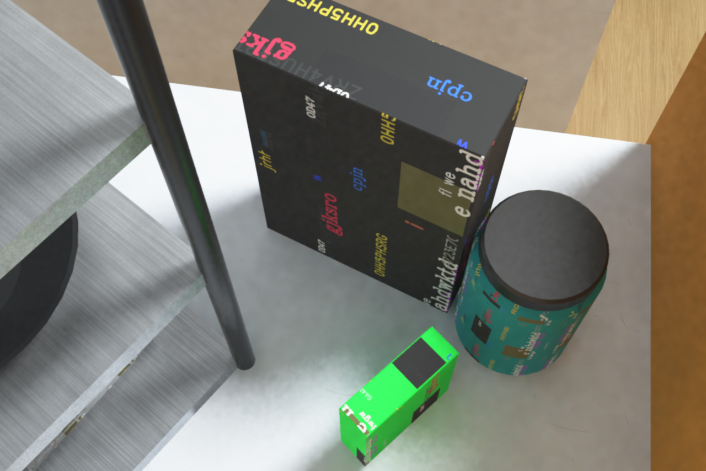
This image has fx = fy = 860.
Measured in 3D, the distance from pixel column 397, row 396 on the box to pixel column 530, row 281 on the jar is 10.7 cm.
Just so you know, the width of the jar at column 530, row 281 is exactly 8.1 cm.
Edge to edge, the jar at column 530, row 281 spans 8.1 cm.
